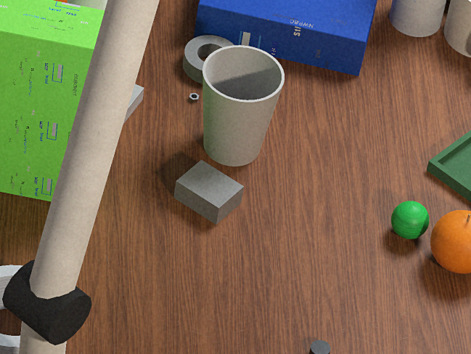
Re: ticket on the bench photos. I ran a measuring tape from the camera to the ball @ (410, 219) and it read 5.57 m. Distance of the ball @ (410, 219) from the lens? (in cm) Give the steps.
Depth ≈ 557.0 cm (as stated)
Answer: 557.0 cm
